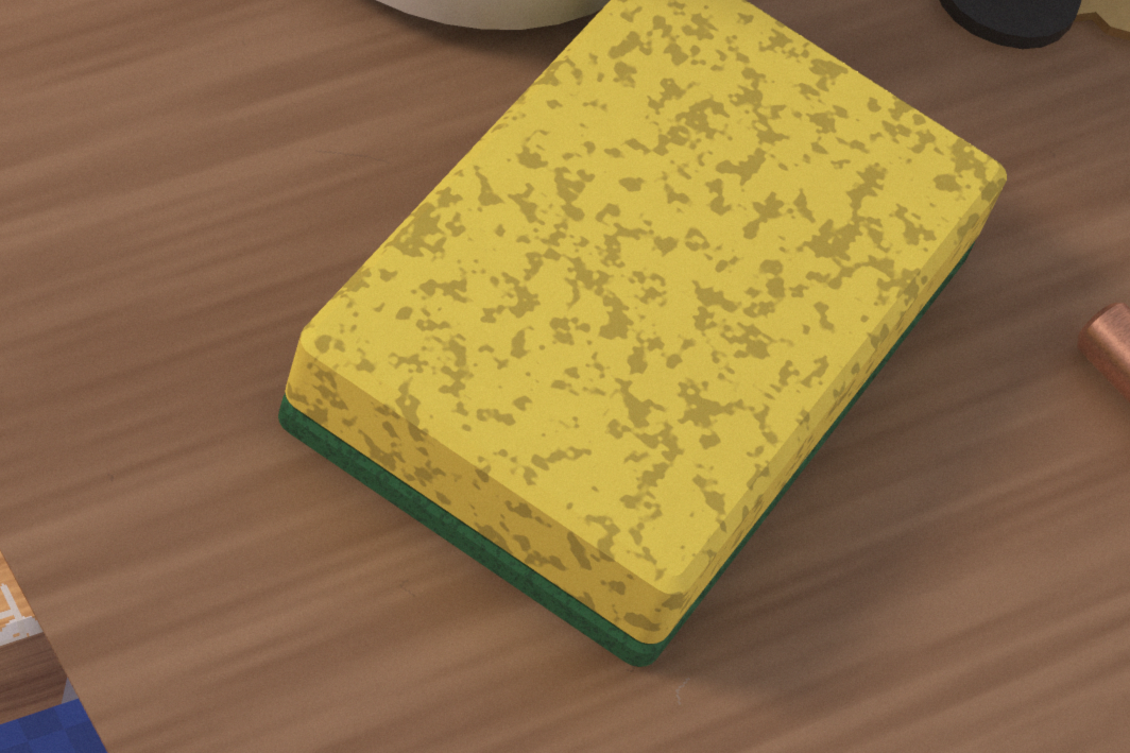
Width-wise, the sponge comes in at 7.3 centimeters.
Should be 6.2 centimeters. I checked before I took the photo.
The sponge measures 6.2 centimeters across.
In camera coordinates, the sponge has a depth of 50.1 centimeters.
